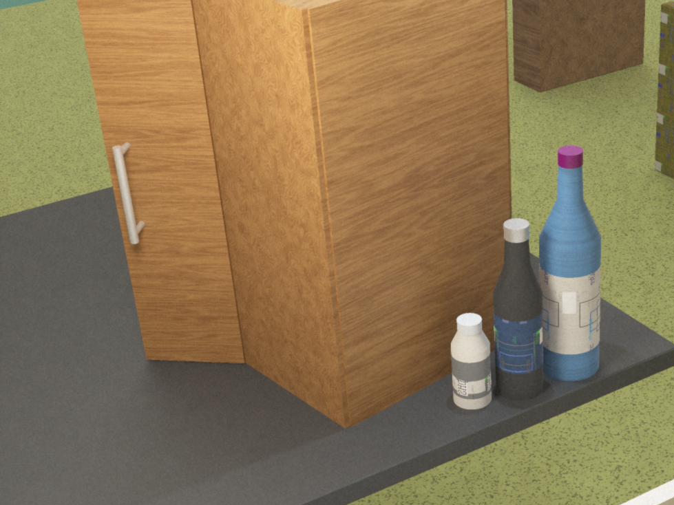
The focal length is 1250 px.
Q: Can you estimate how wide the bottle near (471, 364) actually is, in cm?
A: approx. 5 cm
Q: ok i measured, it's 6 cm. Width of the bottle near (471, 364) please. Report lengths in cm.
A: 6 cm
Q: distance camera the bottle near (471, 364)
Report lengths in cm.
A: approx. 198 cm
